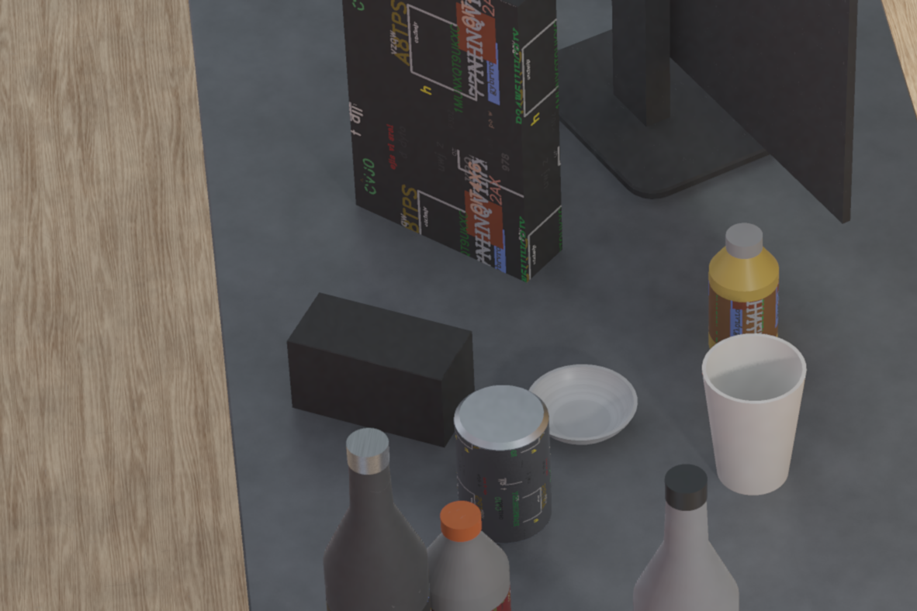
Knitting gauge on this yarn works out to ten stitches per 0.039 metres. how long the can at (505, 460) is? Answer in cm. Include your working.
Distance ≈ 329.8 cm
Opposite edges: (500, 385), (506, 542)
Apparent size = √((506 - 500)² + (542 - 385)²) = 157 px
Focal length ≈ 4200 px
True size = distance × apparent size / focal length = 329.8 × 157 / 4200 = 12.3 cm
